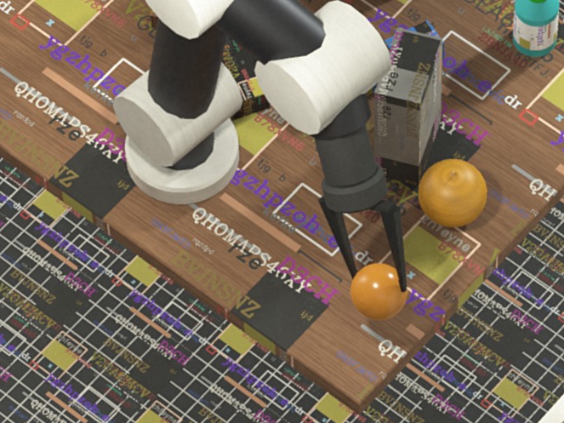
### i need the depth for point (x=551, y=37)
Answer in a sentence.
In camera coordinates, point (x=551, y=37) has a depth of 441 cm.

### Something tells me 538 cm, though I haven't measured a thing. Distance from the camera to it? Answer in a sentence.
The z-distance from the camera to point (x=551, y=37) is 441 cm.

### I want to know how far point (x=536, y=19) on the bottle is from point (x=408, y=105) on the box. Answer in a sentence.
The 3D distance between point (x=536, y=19) on the bottle and point (x=408, y=105) on the box comes to 27 cm.

